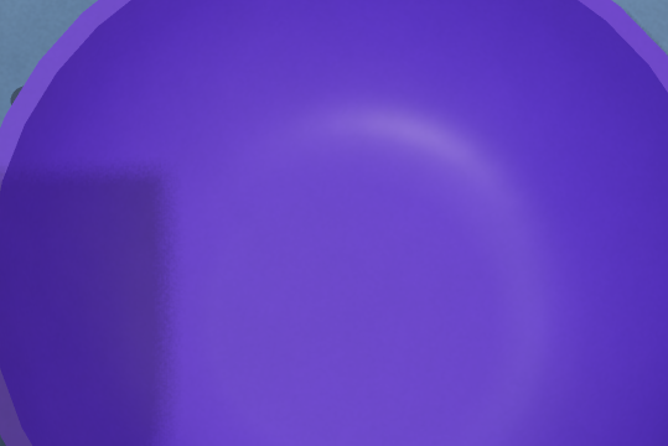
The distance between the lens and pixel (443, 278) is 37 centimeters.
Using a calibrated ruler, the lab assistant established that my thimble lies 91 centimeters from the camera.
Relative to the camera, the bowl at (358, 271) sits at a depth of 37 centimeters.
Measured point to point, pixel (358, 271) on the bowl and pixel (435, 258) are 1 centimeter apart.
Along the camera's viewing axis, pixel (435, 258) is 38 centimeters out.
